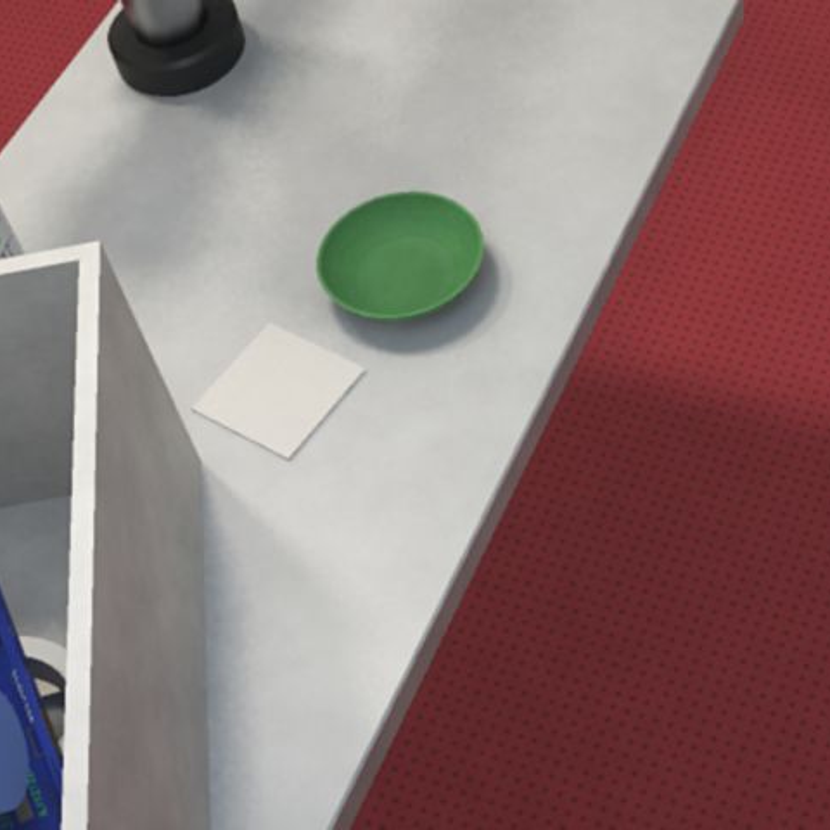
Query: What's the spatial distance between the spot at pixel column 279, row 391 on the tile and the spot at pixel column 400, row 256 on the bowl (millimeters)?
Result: 140
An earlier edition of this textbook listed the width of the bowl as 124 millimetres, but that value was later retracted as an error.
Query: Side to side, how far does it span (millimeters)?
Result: 118
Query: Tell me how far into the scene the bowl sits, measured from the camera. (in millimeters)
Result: 1249
